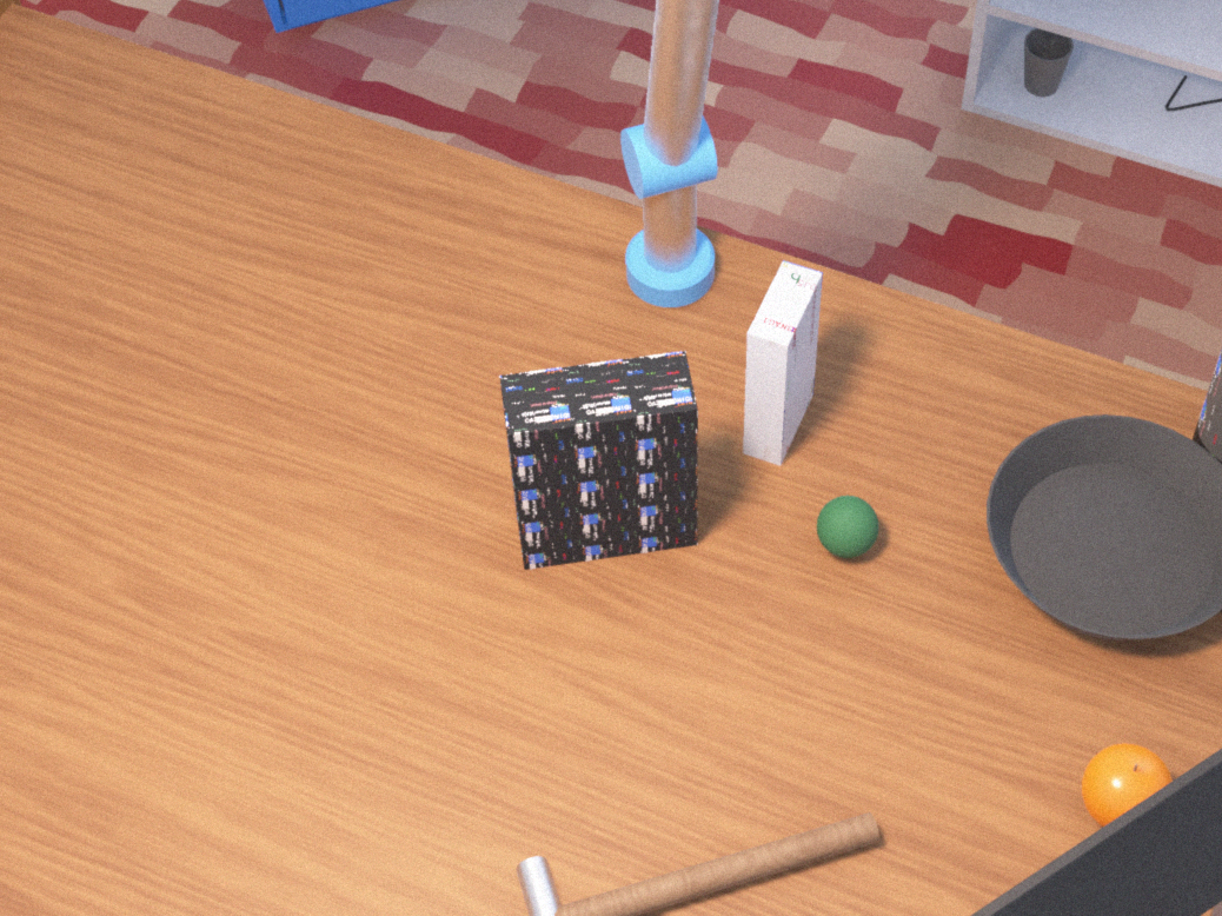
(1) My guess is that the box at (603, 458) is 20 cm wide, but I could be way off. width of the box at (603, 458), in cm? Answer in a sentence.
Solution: Width-wise, the box at (603, 458) comes in at 16 cm.
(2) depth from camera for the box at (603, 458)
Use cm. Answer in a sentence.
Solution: The box at (603, 458) has a depth from the camera of 179 cm.
